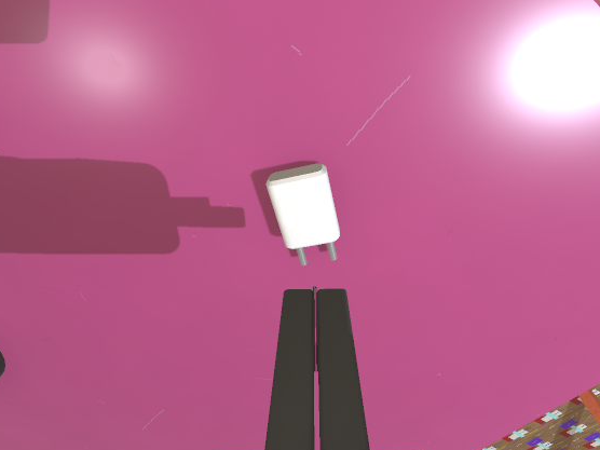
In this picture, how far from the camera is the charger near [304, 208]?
Approx. 6.9 inches.

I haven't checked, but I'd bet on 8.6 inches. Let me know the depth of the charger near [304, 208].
Approx. 6.9 inches.

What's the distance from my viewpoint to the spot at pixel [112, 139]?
Approx. 7.2 inches.

